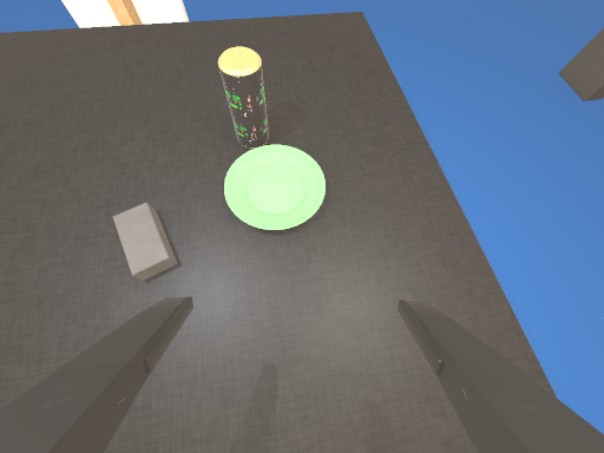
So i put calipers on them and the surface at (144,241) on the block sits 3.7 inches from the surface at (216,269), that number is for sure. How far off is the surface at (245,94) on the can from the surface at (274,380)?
I get 13.7 inches.
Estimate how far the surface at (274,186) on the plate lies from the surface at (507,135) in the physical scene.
I get 68.1 inches.
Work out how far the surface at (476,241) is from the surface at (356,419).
11.2 inches
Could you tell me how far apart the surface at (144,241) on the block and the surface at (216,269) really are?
Based on your figure, 3.7 inches.
